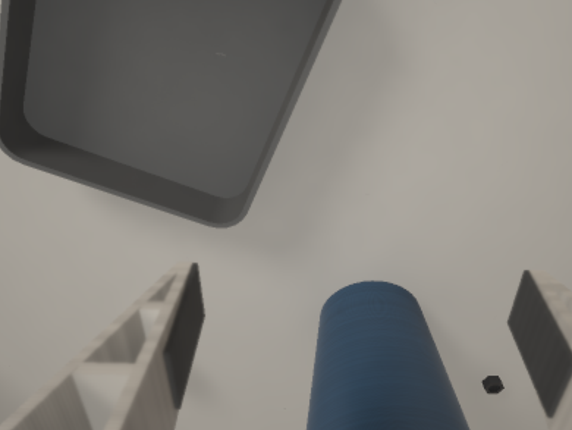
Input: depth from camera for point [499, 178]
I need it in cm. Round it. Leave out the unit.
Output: 20
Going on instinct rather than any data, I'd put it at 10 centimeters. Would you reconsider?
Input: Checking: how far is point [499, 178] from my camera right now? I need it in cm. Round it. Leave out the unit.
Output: 20
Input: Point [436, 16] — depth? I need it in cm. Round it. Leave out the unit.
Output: 17
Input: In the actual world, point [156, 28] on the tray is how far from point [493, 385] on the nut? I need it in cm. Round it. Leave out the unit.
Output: 24
